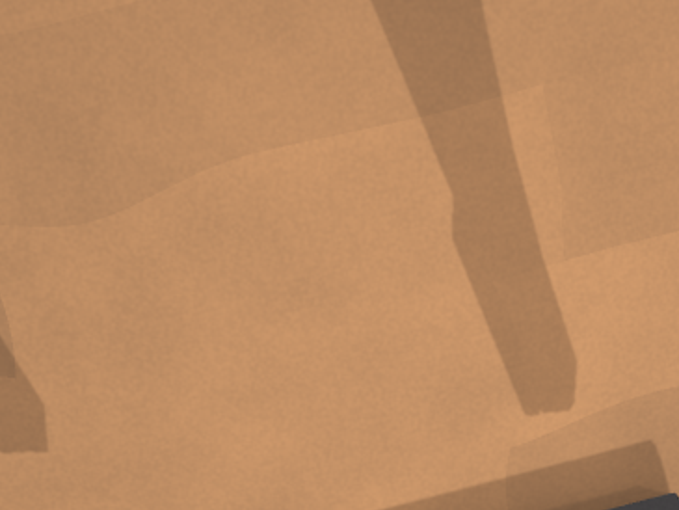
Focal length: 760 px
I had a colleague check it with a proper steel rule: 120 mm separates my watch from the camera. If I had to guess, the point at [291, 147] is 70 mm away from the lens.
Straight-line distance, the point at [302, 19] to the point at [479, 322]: 48 mm.
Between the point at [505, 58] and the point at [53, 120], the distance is 61 mm.
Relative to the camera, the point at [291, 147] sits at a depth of 106 mm.
